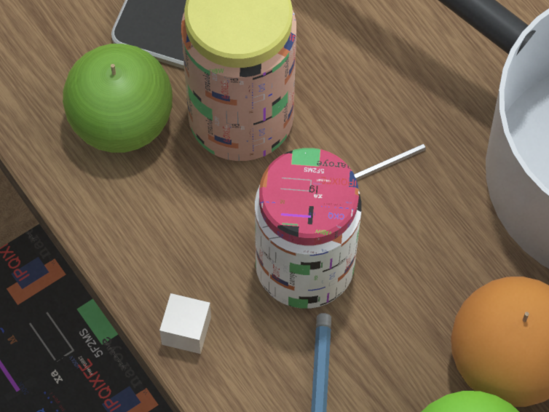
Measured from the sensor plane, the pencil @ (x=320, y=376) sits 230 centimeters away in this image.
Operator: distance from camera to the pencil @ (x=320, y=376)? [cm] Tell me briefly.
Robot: It's 230 centimeters away.
